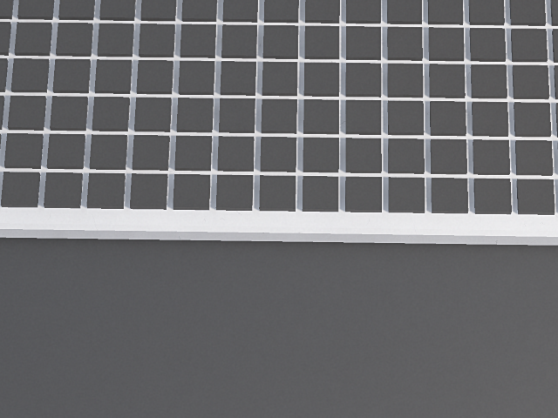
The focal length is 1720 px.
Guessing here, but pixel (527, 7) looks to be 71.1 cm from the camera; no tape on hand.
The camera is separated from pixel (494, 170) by 76.5 cm.
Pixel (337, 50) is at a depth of 78.9 cm.
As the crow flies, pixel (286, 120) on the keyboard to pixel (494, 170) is 9.6 cm.
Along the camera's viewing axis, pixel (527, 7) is 79.7 cm out.
